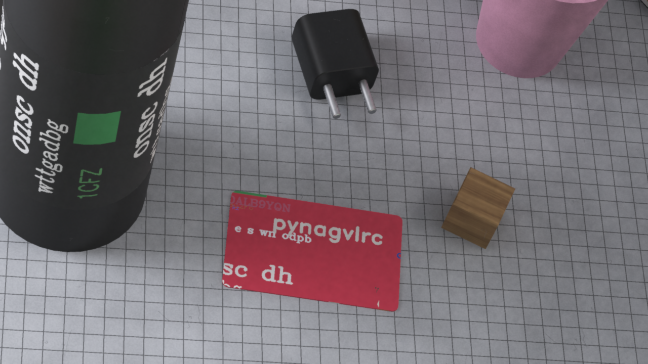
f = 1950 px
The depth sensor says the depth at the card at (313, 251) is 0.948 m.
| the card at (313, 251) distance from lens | 0.948 m |
